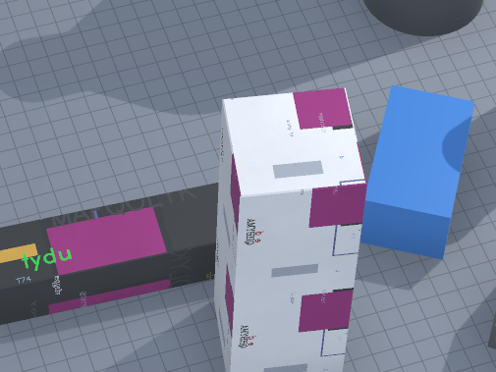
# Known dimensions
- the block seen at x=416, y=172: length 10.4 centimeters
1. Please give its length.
10.4 centimeters.
